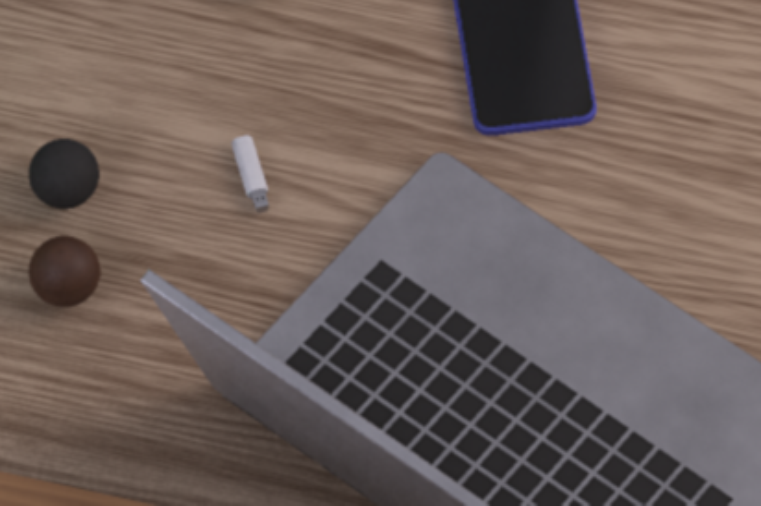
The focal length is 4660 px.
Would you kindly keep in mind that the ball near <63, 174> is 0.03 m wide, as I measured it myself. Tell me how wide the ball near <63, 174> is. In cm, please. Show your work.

Physical size ≈ 3.0 cm (as stated)
No estimate is needed, so the answer is 3.0 cm.
